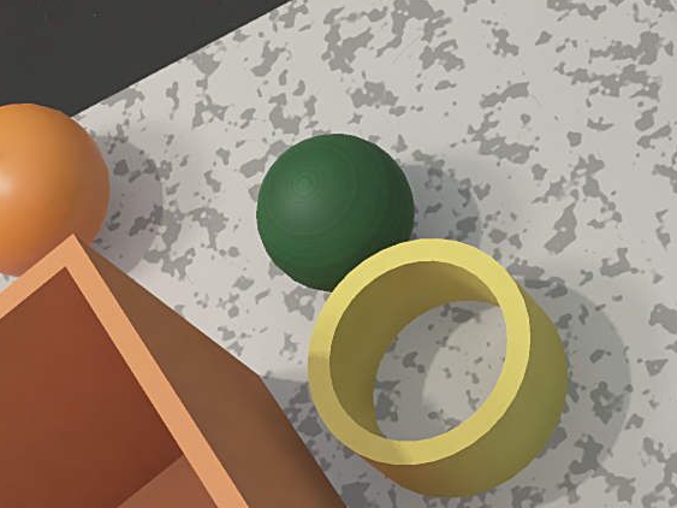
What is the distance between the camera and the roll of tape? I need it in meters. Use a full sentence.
The z-distance from the camera to the roll of tape is 1.067 meters.
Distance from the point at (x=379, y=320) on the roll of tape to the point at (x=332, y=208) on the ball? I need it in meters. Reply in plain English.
Straight-line distance, the point at (x=332, y=208) on the ball to the point at (x=379, y=320) on the roll of tape: 0.055 meters.
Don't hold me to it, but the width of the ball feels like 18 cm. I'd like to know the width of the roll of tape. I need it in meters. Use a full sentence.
The width across the roll of tape works out to 0.106 meters.
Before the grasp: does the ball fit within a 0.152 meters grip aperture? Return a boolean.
true
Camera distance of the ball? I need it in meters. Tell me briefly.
The scene depth at the ball is 1.045 meters.
